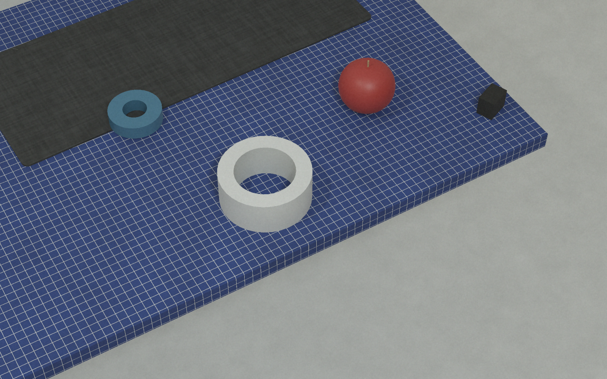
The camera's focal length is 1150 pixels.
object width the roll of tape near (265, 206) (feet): 0.4
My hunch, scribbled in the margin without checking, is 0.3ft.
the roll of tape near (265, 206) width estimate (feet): 0.4
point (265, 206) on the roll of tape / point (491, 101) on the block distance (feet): 1.1
